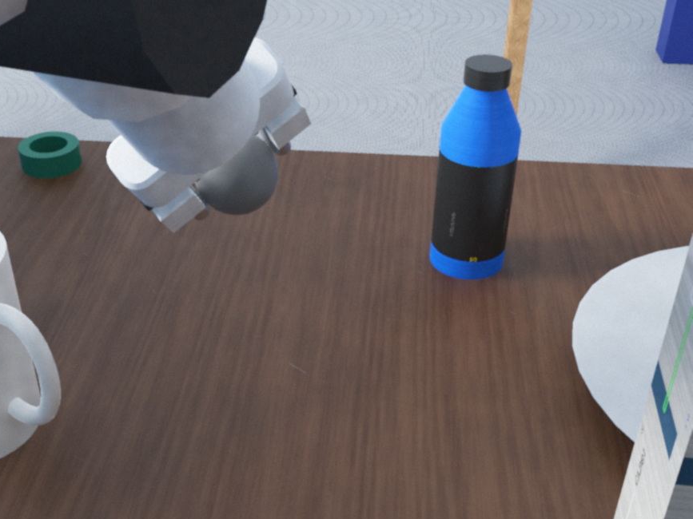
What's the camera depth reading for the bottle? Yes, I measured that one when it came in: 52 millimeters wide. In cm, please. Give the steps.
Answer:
True size = 5.2 cm (as stated)
Endpoints: (438, 162), (516, 171)
Size in the image = √((516 − 438)² + (171 − 162)²) = 79 px
Focal length ≈ 940 px
Depth = focal length × true size ÷ size in the image = 940 × 5.2 ÷ 79 = 61.9 cm
